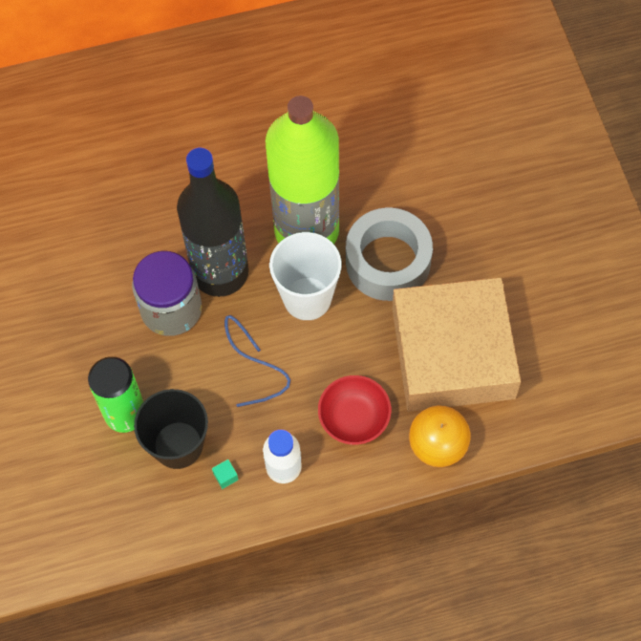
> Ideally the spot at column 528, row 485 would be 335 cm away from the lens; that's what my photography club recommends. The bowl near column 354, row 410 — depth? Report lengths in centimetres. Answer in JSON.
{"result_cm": 181}
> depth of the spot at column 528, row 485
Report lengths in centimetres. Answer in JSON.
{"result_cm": 244}
